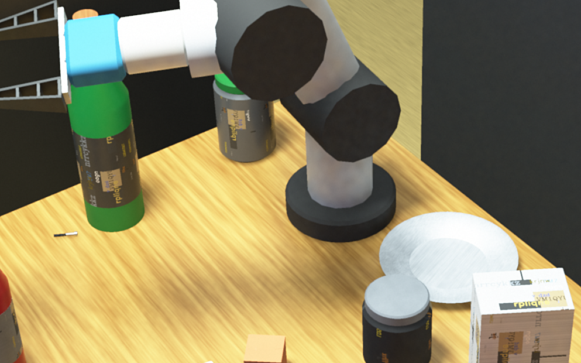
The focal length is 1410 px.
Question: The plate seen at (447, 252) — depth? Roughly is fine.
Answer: 175cm.

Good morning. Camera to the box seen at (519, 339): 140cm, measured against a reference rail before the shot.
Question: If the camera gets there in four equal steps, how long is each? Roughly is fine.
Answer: 35cm.

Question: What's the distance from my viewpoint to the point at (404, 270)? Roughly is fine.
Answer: 166cm.

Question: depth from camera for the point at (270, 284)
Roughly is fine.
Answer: 166cm.

